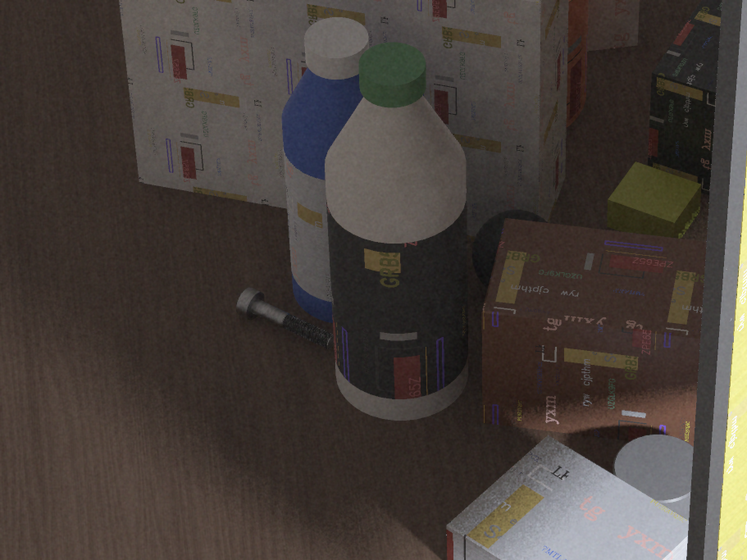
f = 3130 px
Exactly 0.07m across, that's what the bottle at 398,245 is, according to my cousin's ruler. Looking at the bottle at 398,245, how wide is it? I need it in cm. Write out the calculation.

Real span ≈ 7.0 cm (from the question)
No estimate is needed, so the answer is 7.0 cm.
